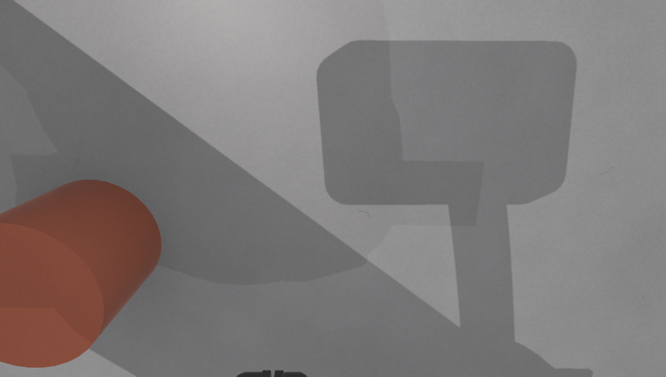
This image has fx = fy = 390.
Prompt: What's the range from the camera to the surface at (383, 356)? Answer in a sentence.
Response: The camera sees the surface at (383, 356) at a depth of 12.4 cm.

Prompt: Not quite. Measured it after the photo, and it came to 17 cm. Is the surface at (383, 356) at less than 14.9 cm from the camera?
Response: nope

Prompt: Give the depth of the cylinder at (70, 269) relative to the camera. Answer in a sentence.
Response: The z-distance from the camera to the cylinder at (70, 269) is 10.9 cm.

